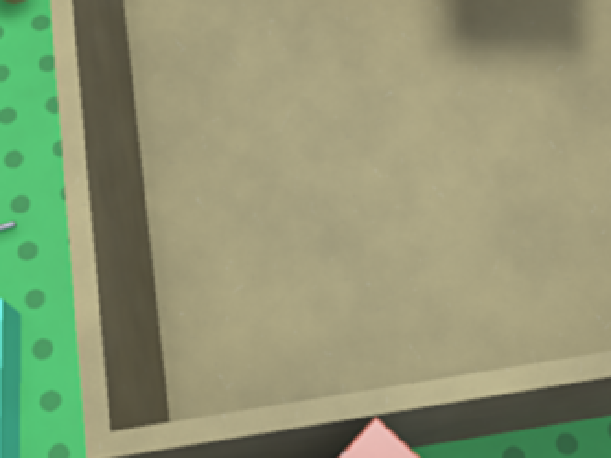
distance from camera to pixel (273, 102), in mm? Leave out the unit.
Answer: 576
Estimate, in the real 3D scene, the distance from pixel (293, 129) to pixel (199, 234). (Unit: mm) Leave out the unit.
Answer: 86
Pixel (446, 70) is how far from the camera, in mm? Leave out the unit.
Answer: 582
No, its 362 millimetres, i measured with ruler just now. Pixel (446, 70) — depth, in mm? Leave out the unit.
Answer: 362
